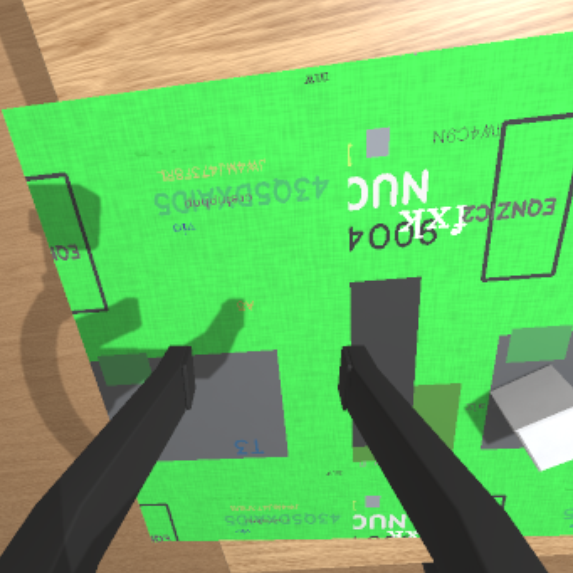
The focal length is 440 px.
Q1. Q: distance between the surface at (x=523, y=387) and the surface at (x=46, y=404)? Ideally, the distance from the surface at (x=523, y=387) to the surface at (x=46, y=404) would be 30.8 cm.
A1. They're about 143.9 cm apart.

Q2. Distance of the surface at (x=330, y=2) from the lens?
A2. Roughly 25.1 cm from the viewpoint.

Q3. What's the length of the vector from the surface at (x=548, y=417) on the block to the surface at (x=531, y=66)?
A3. Around 21.6 cm.

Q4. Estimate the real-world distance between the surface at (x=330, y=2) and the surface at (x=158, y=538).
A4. About 47.4 cm.

